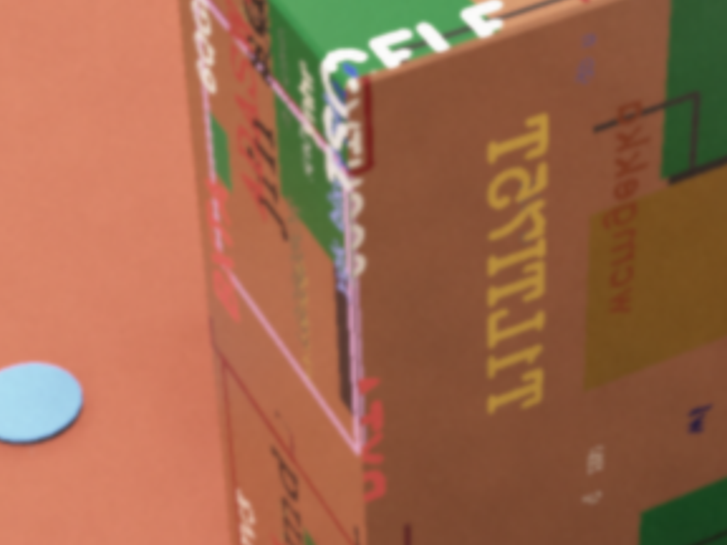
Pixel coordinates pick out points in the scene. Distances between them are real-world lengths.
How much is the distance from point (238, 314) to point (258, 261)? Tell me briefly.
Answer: About 2.3 centimeters, straight-line.
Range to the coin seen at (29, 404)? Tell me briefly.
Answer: It's roughly 53.4 centimeters from the lens.
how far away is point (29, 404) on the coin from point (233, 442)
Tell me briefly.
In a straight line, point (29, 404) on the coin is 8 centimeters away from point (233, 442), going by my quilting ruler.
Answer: Using the given value, 8 centimeters.
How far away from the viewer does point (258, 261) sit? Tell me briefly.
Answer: The camera is 41.9 centimeters from point (258, 261).
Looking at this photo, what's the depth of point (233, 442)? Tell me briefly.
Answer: The depth is 47.1 centimeters.
